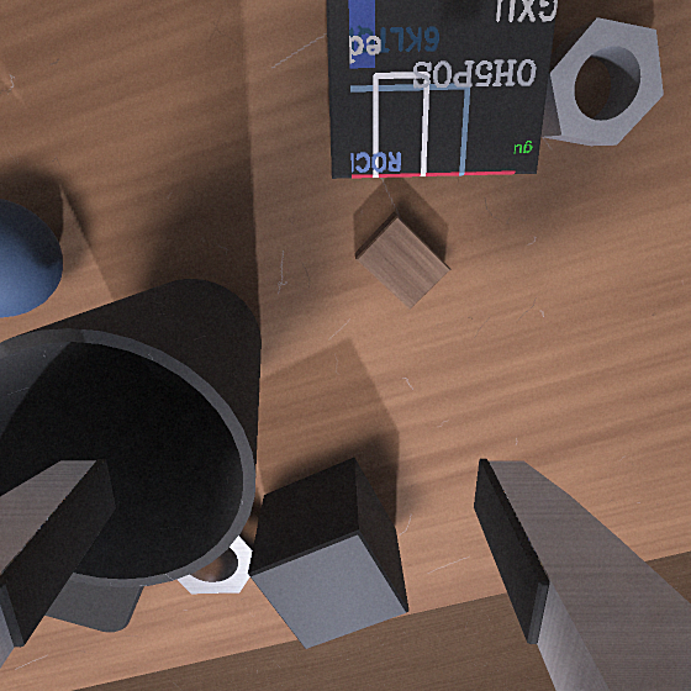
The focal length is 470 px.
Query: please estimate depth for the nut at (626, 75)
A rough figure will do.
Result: 15 centimeters
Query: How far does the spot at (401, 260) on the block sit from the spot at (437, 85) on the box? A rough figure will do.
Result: 6 centimeters
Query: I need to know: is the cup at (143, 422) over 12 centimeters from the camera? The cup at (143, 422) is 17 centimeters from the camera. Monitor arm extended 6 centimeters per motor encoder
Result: yes
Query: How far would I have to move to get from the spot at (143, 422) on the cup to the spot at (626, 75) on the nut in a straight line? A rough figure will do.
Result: 20 centimeters
